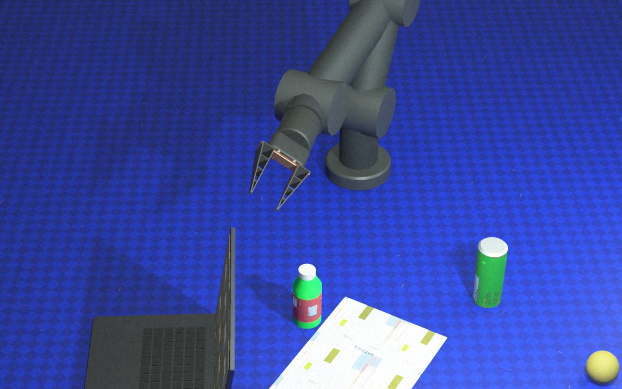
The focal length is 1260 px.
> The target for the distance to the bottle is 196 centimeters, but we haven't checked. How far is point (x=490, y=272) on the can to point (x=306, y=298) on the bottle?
33 centimeters
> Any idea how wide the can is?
5 centimeters
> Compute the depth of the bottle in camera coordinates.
223 centimeters
